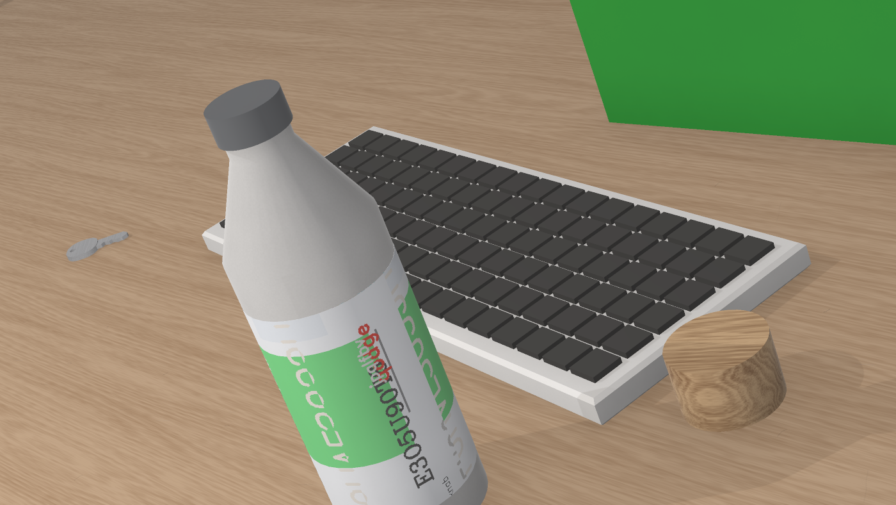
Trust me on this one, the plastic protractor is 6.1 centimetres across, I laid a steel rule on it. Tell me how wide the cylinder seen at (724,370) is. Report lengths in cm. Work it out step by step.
Depth ≈ 68.1 cm
Endpoints: (673, 387), (777, 354)
Size in pixels = sqrt((777 - 673)^2 + (387 - 354)^2) = 109 px
Focal length ≈ 1710 px
Actual size = depth * size in pixels / focal length = 68.1 * 109 / 1710 = 4.3 cm
